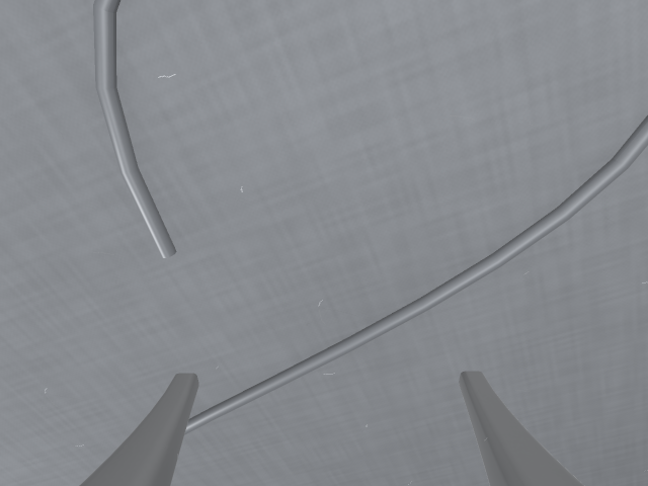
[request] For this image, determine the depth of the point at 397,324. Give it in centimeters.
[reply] 19 cm
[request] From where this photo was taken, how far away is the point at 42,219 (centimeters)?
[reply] 17 cm
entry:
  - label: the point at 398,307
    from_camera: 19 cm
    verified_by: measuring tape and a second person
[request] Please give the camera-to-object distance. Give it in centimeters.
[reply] 19 cm
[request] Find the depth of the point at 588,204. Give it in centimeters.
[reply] 17 cm
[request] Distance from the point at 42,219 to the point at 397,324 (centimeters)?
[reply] 15 cm
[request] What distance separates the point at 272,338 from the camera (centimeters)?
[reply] 20 cm
